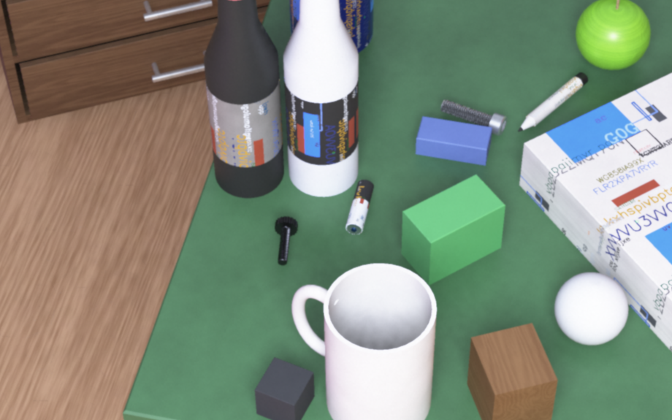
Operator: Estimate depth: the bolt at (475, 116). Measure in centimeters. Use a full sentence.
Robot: The distance from the camera to the bolt at (475, 116) is 145.7 centimetres.
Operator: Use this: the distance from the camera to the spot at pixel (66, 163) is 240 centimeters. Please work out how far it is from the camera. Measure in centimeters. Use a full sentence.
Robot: The spot at pixel (66, 163) is at a depth of 240 centimetres.
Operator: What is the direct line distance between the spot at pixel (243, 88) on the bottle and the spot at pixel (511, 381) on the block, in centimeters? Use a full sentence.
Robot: Taking depth into account, the spot at pixel (243, 88) on the bottle and the spot at pixel (511, 381) on the block are 30.3 centimetres apart.
